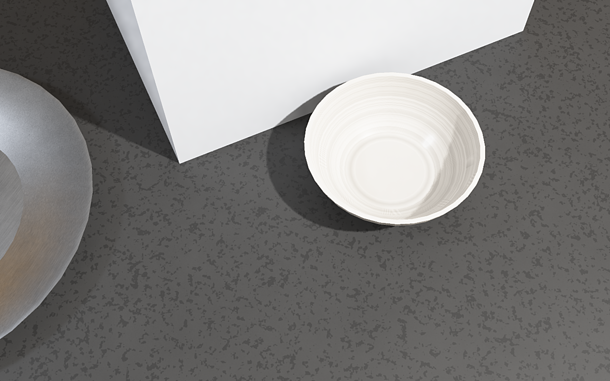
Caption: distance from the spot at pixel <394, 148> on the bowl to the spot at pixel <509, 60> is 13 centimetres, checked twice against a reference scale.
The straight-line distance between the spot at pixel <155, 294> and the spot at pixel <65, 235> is 7.3 centimetres.
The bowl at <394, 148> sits 54.8 centimetres from the camera.
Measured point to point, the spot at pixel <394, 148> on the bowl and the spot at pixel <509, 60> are 13 centimetres apart.
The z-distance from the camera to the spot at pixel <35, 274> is 48.9 centimetres.
